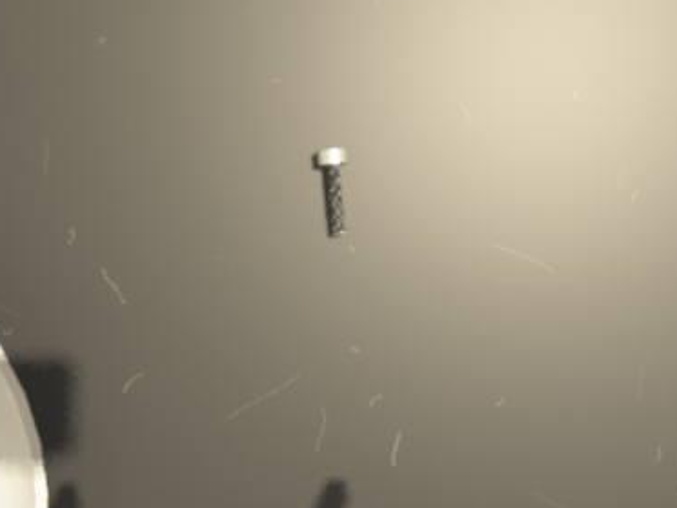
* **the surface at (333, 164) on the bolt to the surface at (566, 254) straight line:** 8.1 cm
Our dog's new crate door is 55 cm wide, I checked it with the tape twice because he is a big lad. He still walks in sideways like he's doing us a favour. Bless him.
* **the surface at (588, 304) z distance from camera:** 31.2 cm
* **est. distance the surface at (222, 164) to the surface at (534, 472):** 14.3 cm
